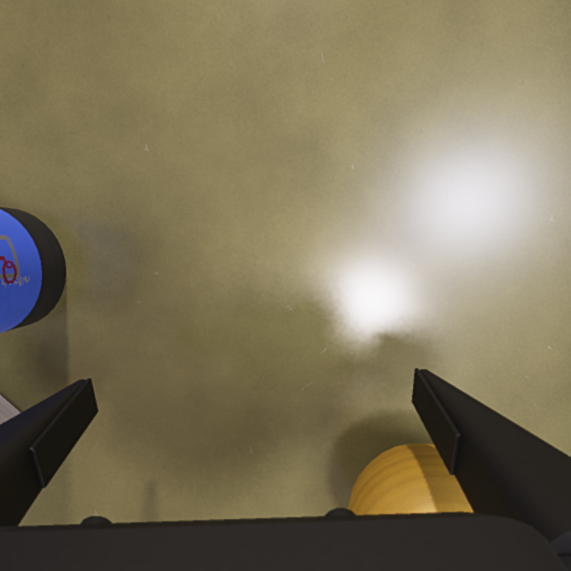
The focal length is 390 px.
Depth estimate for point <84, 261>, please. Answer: Somewhere near 16.2 centimetres.
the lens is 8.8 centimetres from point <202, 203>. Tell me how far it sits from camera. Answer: That's given as 8.8 centimetres.
